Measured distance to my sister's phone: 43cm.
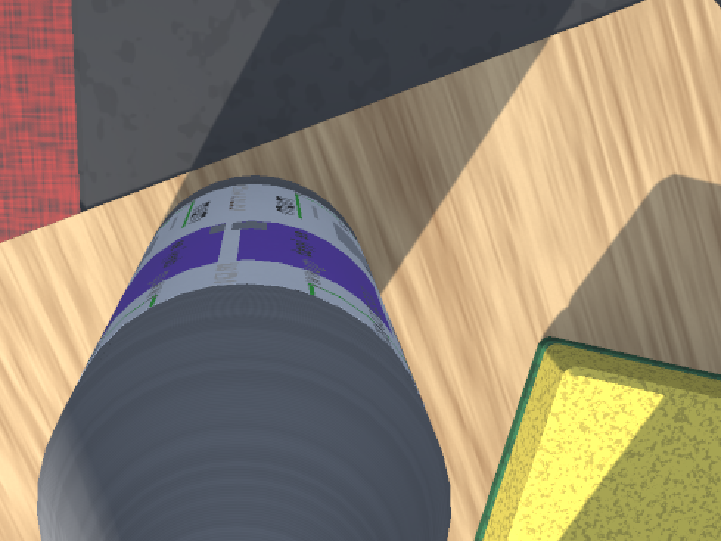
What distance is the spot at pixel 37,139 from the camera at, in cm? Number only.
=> 92.1
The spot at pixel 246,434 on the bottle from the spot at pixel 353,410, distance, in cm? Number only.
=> 1.8
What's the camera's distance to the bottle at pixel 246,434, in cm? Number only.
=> 12.8
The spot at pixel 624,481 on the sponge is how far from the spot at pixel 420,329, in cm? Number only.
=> 7
